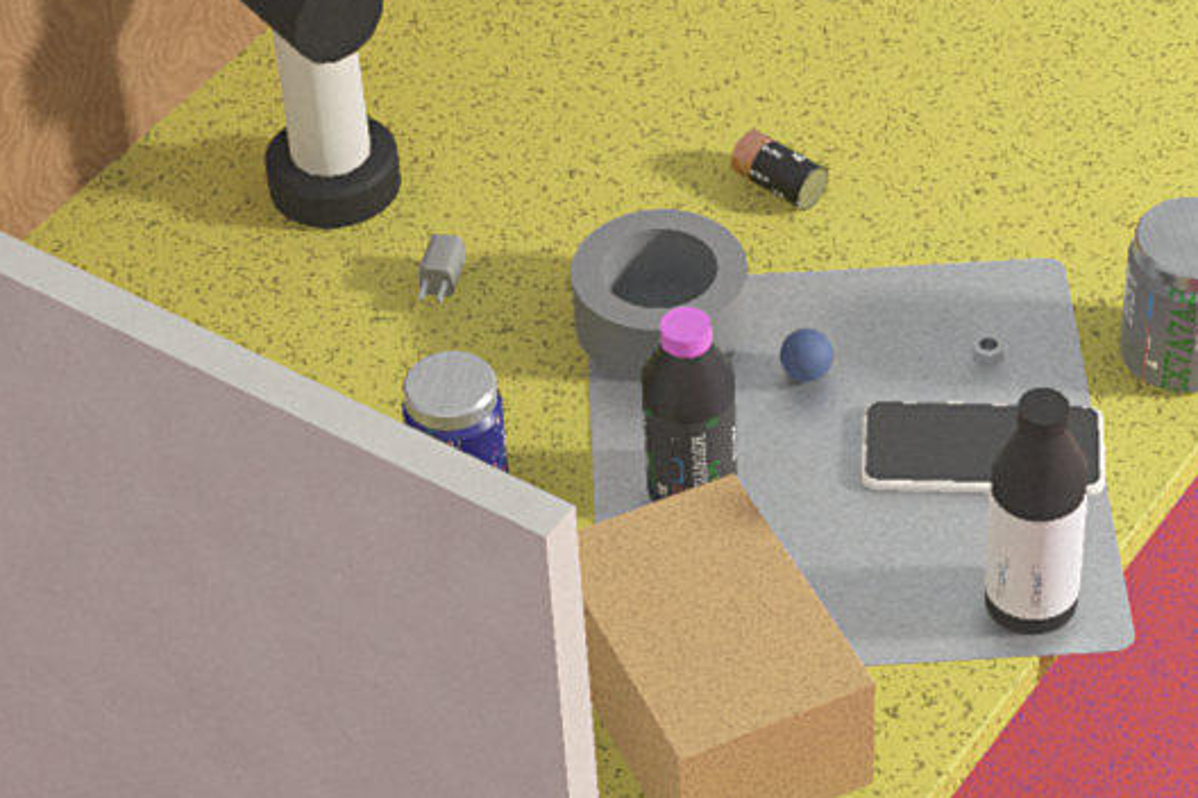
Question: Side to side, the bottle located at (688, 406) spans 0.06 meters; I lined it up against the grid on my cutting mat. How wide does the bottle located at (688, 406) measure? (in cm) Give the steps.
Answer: Physical span: about 6.0 cm (given)
Answer: 6.0 cm
